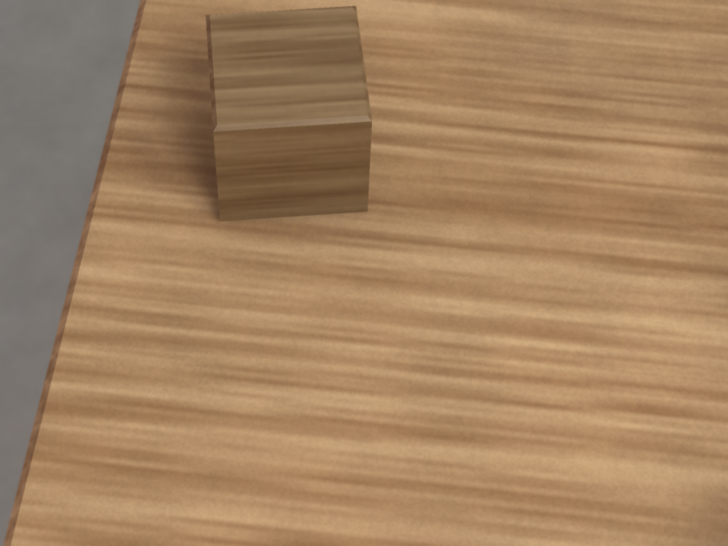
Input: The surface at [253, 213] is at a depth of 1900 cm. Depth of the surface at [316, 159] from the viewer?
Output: Looks like 35.7 cm.
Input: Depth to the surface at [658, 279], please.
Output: Roughly 36.7 cm from the viewpoint.
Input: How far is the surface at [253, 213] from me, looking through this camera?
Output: Roughly 37.1 cm. The 1900 cm figure must have the wrong number or unit.
